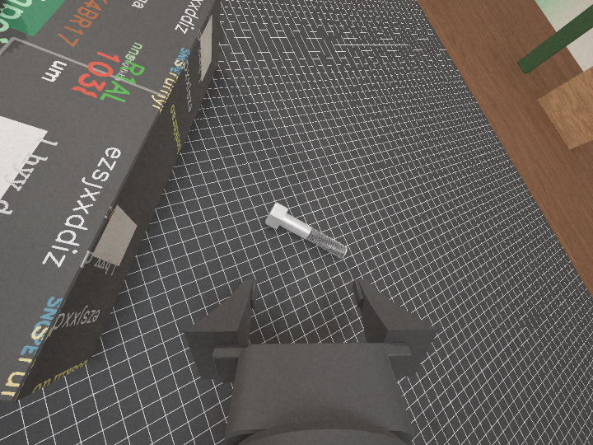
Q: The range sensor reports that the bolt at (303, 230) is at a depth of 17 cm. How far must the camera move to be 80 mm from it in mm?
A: 90
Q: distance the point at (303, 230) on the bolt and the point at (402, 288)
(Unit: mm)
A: 98
